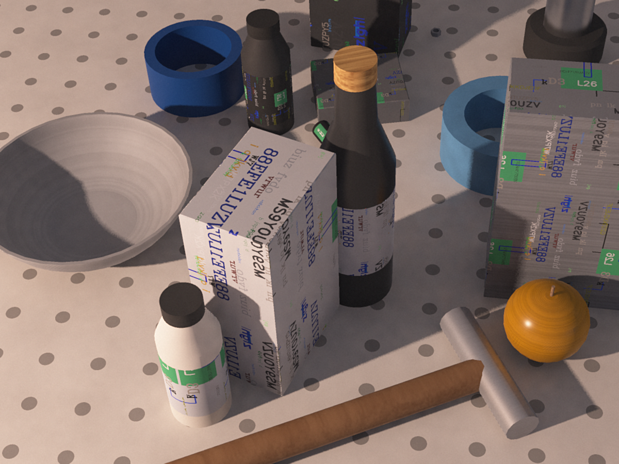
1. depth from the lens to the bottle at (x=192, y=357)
71.8 cm.
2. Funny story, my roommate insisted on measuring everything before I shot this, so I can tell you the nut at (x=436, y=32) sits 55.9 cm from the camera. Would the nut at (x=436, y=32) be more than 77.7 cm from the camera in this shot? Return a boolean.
False
